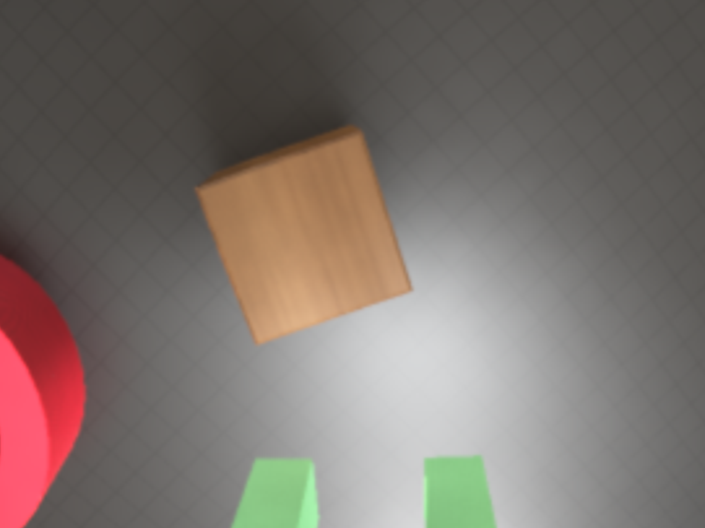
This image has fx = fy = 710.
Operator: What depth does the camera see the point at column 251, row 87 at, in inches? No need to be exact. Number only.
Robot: 10
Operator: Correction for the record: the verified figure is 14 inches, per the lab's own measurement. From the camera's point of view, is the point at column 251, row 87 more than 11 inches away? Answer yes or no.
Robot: yes
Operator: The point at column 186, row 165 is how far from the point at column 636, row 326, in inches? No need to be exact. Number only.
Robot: 11
